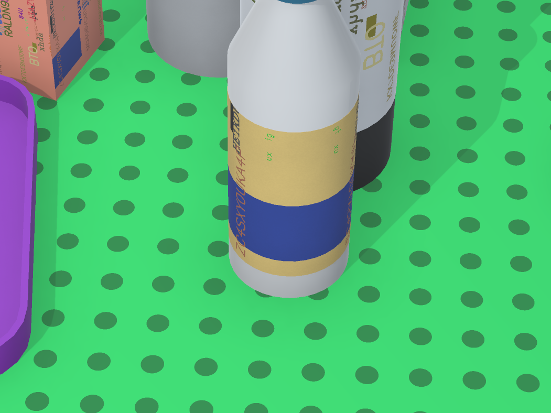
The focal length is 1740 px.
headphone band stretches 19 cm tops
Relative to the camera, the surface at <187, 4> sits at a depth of 87.9 cm.
